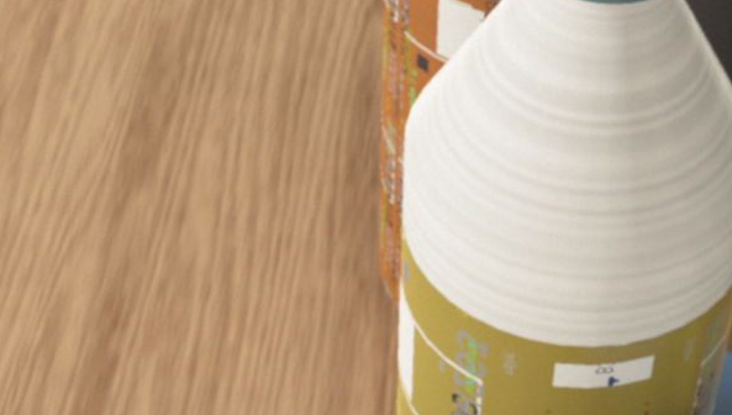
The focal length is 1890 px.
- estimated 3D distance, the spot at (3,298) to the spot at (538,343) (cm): 21.1
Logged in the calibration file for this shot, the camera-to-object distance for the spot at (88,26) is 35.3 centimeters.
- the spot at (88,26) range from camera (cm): 35.3
